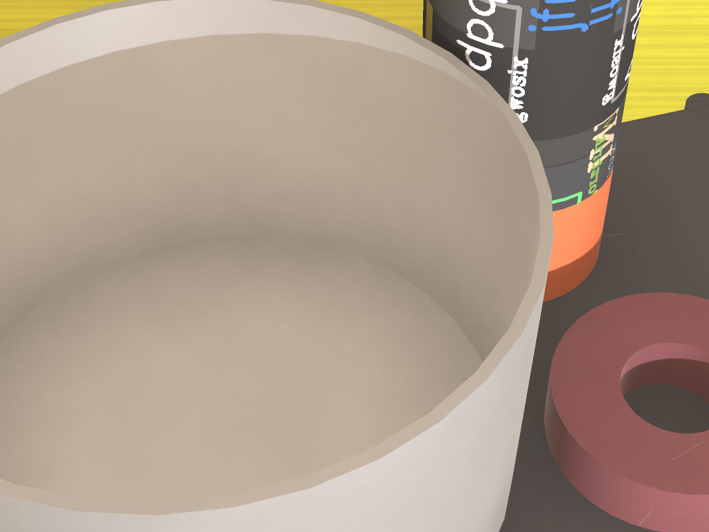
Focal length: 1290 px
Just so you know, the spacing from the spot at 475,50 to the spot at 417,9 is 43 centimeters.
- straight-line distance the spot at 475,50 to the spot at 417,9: 43 centimeters.
